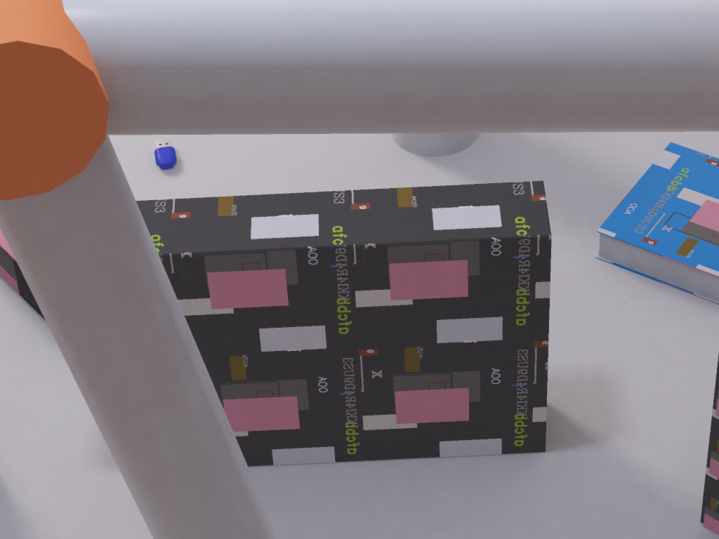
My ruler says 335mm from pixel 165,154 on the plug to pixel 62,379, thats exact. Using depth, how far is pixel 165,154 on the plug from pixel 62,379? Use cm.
33.5 cm

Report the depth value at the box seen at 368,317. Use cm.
171.9 cm

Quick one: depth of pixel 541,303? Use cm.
171.3 cm

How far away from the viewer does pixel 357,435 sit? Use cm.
181.8 cm

